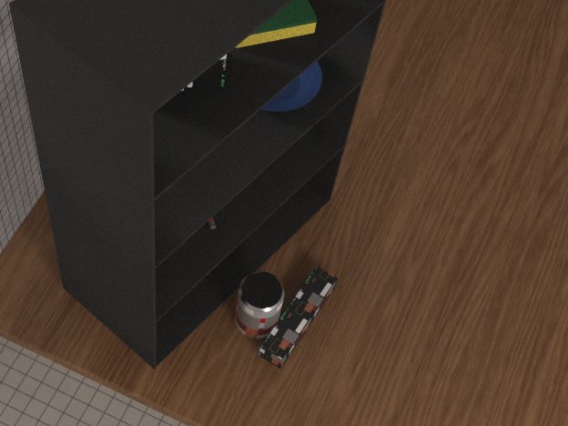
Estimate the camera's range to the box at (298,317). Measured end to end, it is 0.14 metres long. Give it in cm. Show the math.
Real span = 14.0 cm (from the question)
Edges: (268, 361), (327, 272)
Span in pixels = √((327 - 268)² + (361 - 272)²) = 107 px
Focal length ≈ 960 px
Distance = focal length × real span / span in pixels = 960 × 14.0 / 107 = 125.6 cm
